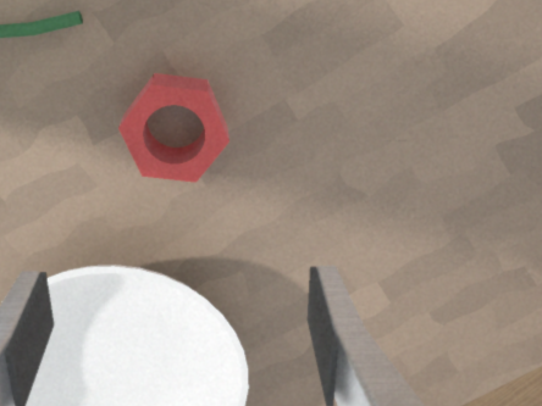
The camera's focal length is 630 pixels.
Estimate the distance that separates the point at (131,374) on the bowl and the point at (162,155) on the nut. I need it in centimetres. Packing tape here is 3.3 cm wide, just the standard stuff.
It's about 12.1 cm.
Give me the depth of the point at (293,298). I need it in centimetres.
Close to 31 cm.
